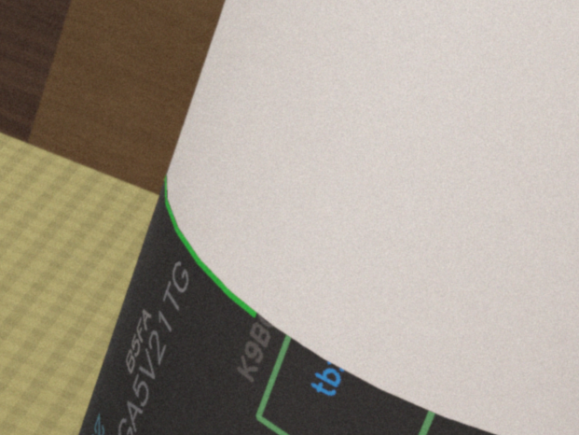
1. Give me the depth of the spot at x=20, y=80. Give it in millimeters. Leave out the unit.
2620
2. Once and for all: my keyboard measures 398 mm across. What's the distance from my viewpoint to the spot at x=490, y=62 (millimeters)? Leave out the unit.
212
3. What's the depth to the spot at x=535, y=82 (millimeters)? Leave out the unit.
211
